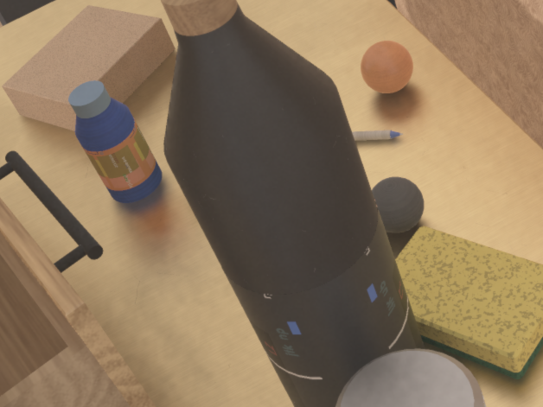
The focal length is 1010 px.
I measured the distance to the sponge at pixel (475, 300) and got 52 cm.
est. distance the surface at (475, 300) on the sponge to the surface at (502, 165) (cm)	12
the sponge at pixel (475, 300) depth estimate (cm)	52
